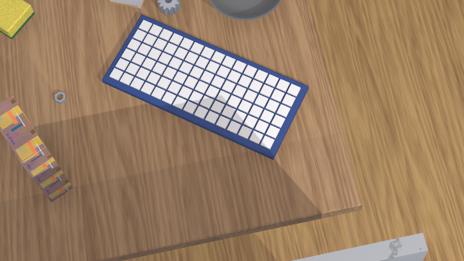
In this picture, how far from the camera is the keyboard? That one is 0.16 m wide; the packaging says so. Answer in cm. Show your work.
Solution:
Physical span ≈ 16.0 cm (your figure)
Endpoints: (188, 120), (221, 49)
Apparent span = √((221 − 188)² + (120 − 49)²) = 78 px
Focal length ≈ 950 px
Distance from the camera = focal length × physical span / apparent span = 950 × 16.0 / 78 = 194.9 cm
